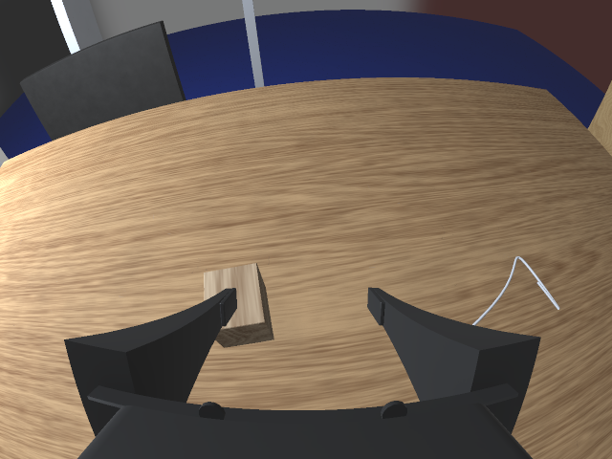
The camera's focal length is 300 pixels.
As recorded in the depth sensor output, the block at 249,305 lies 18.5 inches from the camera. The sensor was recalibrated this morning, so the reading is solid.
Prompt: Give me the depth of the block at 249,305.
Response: 18.5 inches

